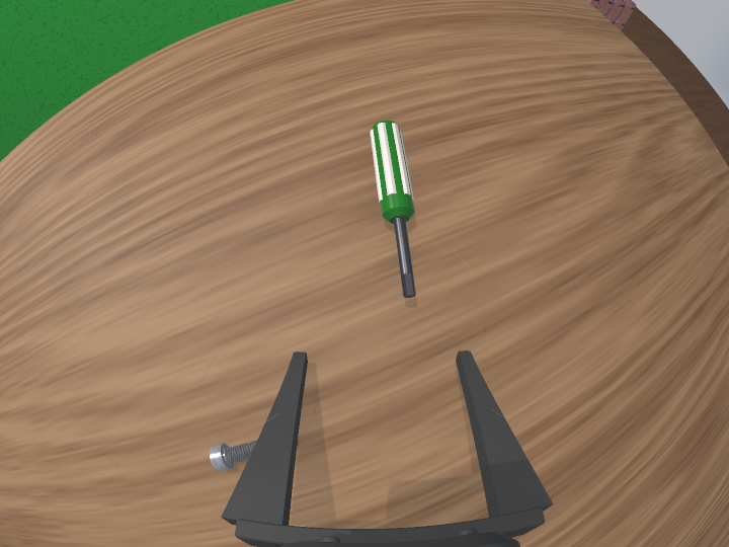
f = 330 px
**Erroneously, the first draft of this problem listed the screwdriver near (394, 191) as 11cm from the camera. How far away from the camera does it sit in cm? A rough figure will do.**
about 15cm

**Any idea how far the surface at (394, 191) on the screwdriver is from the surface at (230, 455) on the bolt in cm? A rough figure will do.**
about 14cm

